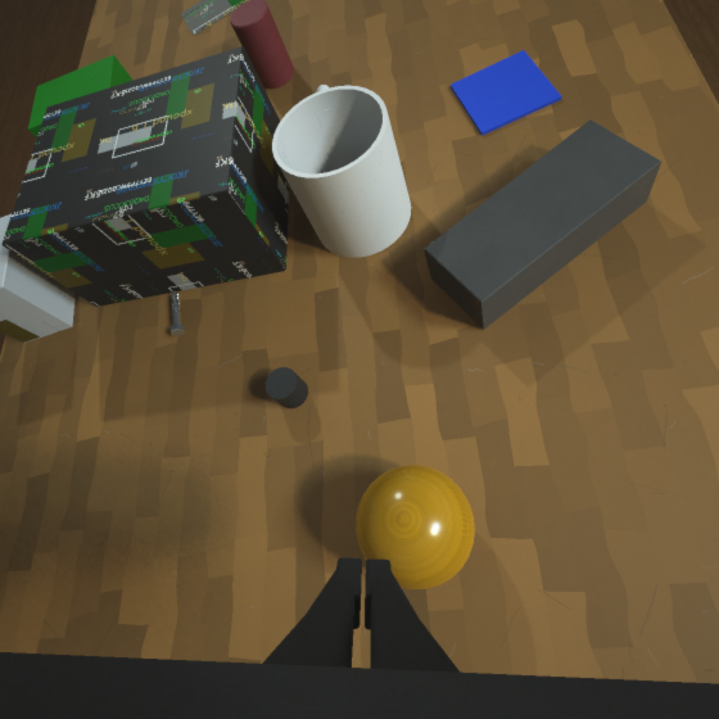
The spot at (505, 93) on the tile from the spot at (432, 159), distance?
7.8 centimetres

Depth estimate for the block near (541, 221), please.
28.9 centimetres

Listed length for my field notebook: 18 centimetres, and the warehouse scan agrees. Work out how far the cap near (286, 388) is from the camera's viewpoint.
30.9 centimetres

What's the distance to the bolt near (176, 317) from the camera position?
37.5 centimetres

